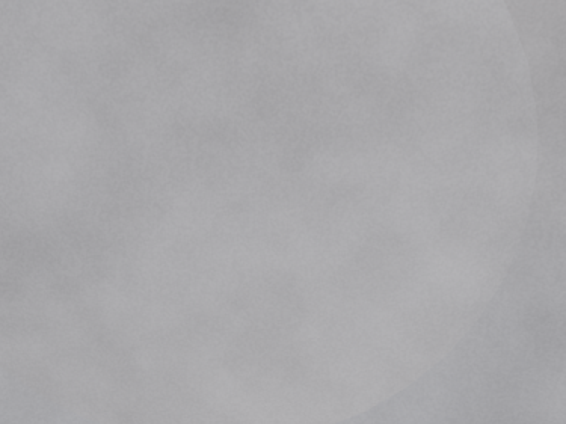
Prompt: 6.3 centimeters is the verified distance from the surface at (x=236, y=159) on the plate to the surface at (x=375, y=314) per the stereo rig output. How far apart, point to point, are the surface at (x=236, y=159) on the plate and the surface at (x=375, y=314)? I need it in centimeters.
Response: 6.3

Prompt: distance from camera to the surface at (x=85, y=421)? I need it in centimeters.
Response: 22.5

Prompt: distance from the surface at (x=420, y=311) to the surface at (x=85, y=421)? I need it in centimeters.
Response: 11

